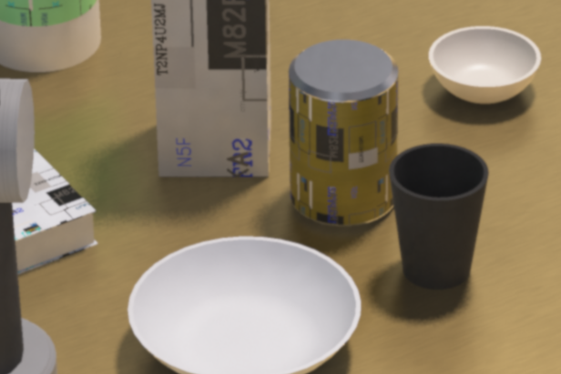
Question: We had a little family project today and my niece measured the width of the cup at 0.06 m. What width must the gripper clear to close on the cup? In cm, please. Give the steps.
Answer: True span = 6.0 cm (from the question)
There's nothing to calculate: the width is 6.0 cm.
